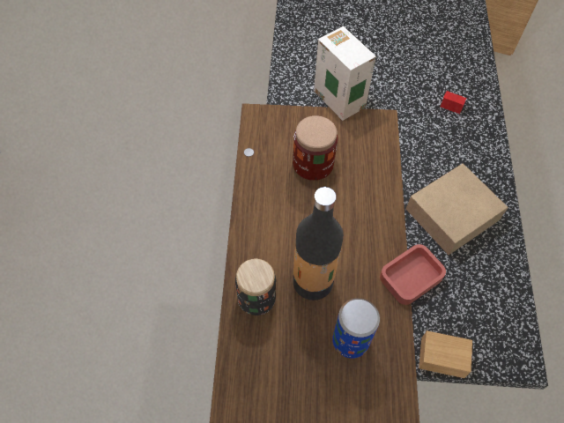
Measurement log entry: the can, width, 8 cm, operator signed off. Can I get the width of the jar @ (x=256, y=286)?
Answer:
8.4 cm wide.
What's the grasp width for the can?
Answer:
8 cm wide.
